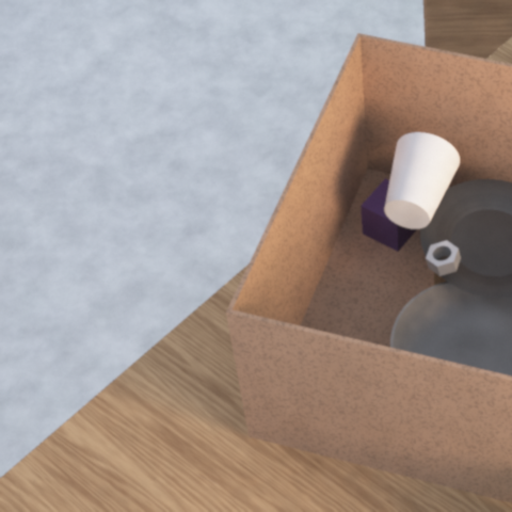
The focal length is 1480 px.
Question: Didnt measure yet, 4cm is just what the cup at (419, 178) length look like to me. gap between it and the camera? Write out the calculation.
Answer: Real size ~ 10.5 cm
Endpoints: (393, 222), (436, 137)
Size in pixels = sqrt((436 - 393)**2 + (222 - 137)**2) = 95 px
Distance from the camera = focal length * real size / size in pixels = 1480 * 10.5 / 95 = 163.6 cm
